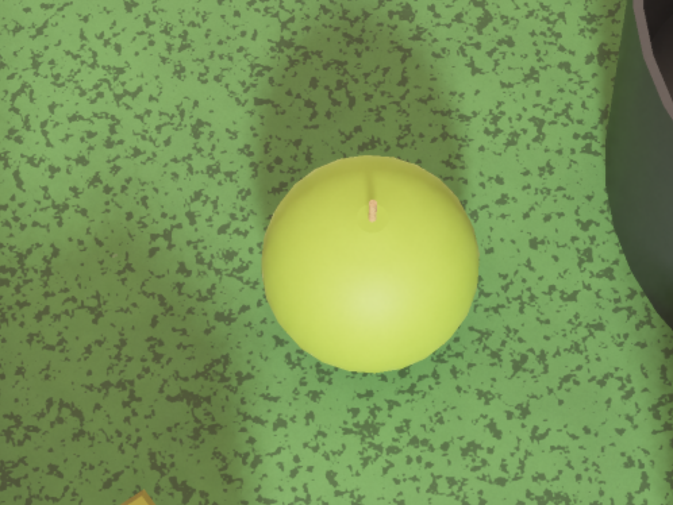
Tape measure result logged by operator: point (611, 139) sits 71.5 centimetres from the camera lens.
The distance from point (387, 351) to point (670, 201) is 8.1 centimetres.
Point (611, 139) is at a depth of 71.5 centimetres.
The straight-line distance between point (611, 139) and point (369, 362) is 9.4 centimetres.
